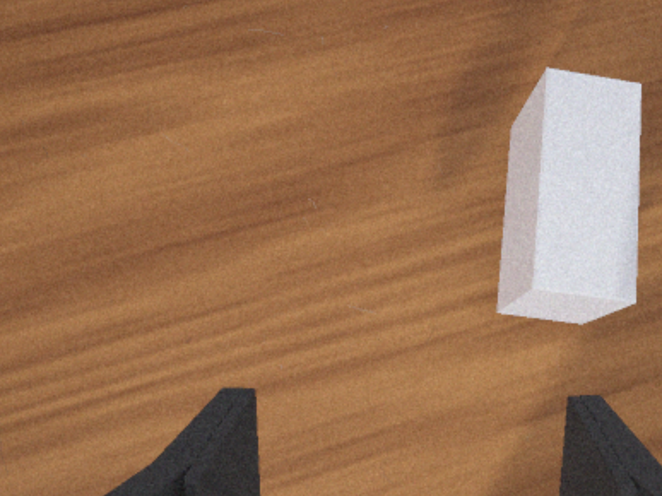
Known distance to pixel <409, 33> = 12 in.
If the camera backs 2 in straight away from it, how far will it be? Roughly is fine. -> That comes to 14 in.
